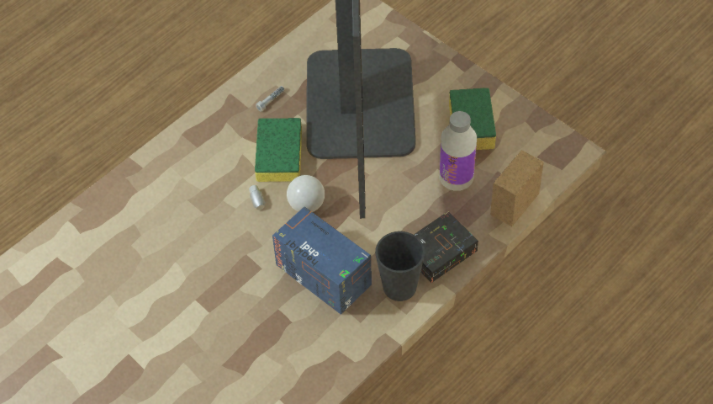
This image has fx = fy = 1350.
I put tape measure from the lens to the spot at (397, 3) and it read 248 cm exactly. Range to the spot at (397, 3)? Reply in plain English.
The z-distance from the camera to the spot at (397, 3) is 248 cm.

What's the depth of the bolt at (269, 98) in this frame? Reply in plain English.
The scene depth at the bolt at (269, 98) is 171 cm.

